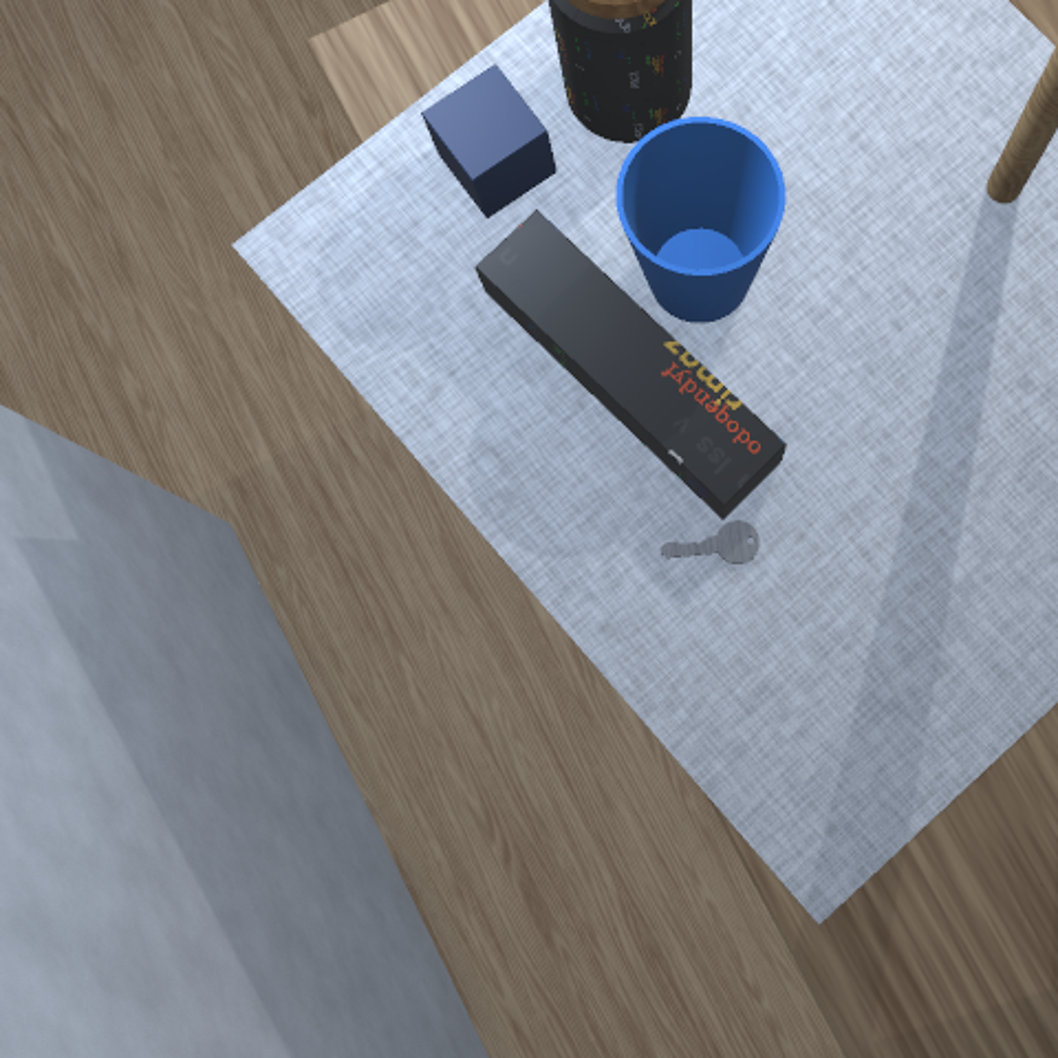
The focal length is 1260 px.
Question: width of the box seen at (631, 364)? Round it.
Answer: 5 cm

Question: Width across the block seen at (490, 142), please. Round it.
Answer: 5 cm

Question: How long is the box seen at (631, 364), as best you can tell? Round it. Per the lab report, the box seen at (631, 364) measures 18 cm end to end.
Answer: 18 cm

